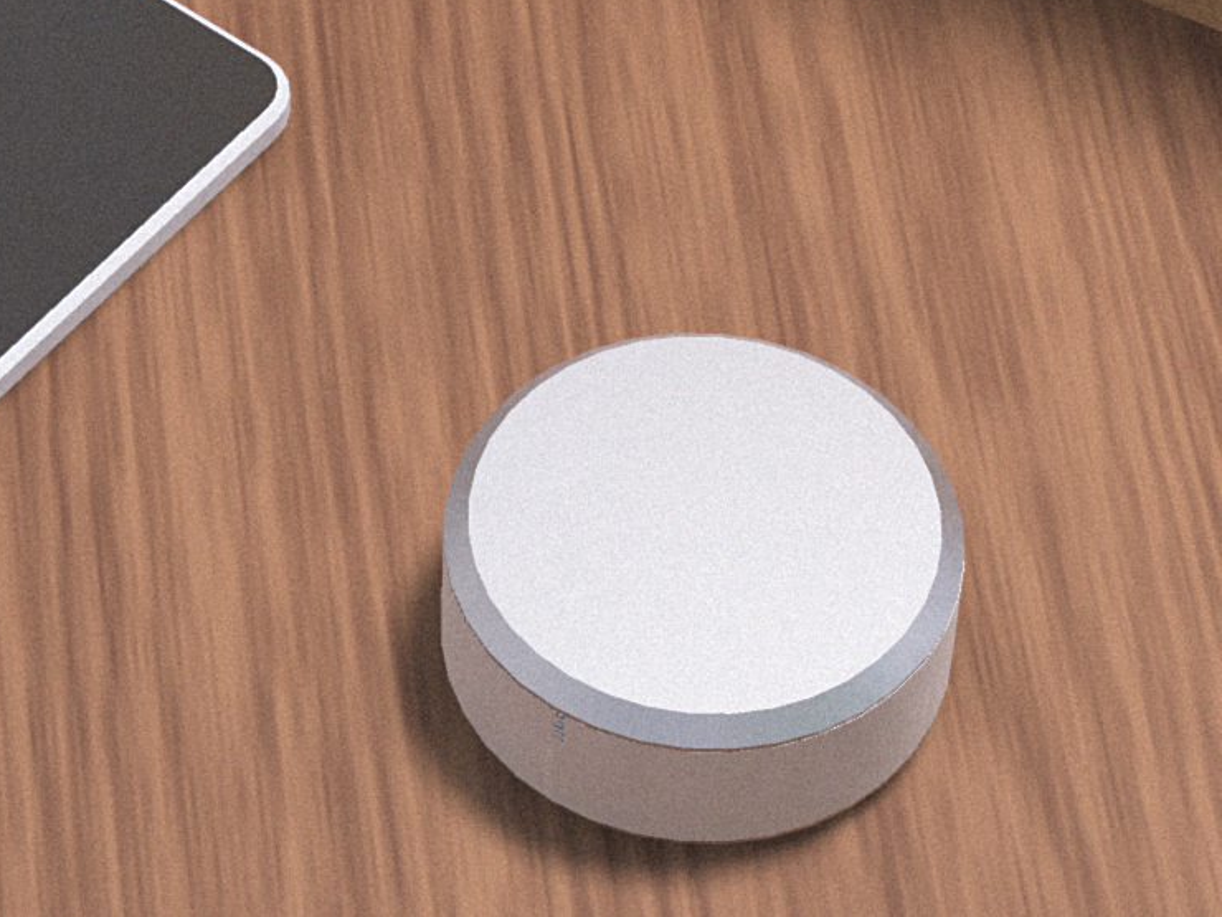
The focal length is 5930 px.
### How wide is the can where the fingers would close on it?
approx. 8.3 cm

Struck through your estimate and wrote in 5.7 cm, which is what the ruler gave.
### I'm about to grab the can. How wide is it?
5.7 cm

